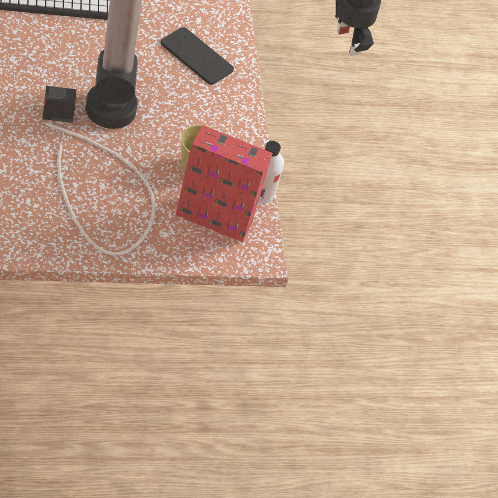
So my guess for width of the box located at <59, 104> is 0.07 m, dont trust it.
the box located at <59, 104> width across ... 0.06 m
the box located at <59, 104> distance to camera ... 3.16 m
